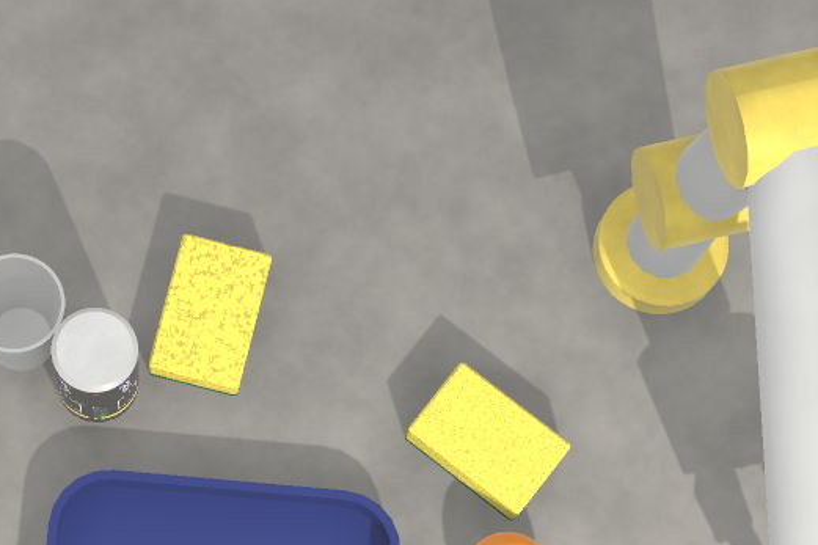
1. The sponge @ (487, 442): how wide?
approximately 0.08 meters
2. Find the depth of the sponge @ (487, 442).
approximately 2 meters
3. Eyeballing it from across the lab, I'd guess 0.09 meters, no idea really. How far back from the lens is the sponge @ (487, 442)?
approximately 2 meters
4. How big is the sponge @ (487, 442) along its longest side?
approximately 0.11 meters
